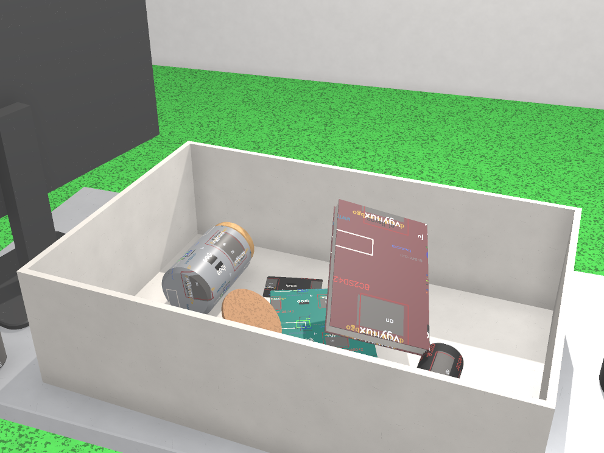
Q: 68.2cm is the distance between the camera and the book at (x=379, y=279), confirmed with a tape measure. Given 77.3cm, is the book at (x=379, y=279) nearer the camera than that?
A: yes
